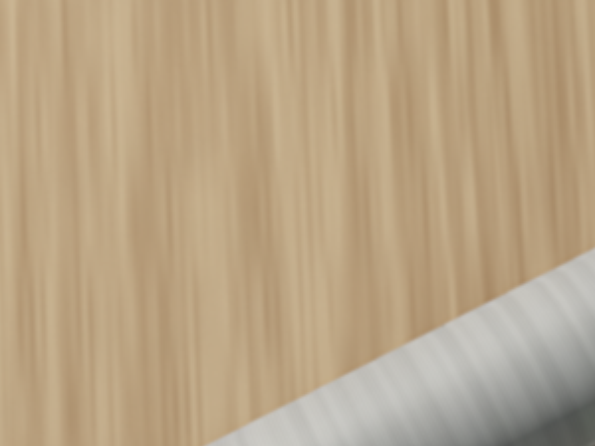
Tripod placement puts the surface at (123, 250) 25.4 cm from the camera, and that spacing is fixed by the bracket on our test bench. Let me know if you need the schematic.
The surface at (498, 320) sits 23.1 cm from the camera.
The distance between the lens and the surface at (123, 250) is 25.4 cm.
